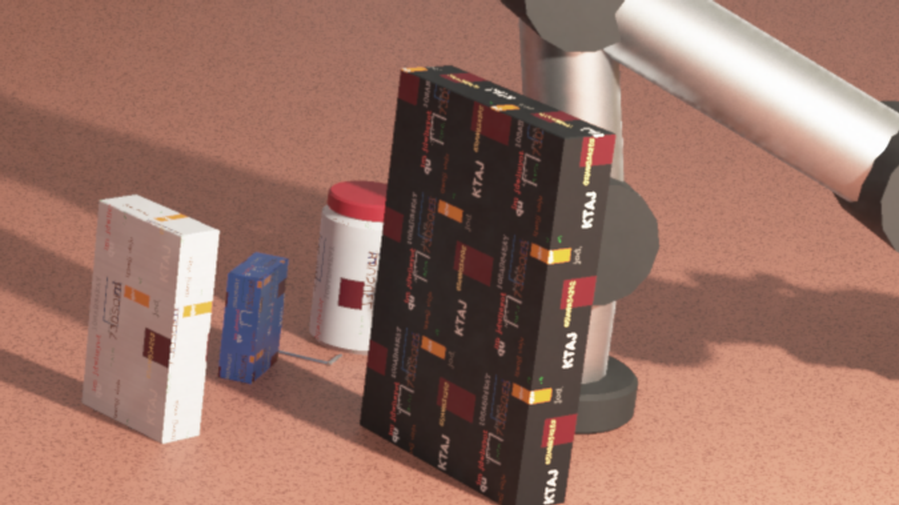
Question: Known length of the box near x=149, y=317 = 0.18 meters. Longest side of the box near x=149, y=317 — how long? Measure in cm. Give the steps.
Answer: Actual size ≈ 18.0 cm (as stated)
No estimate is needed, so the answer is 18.0 cm.
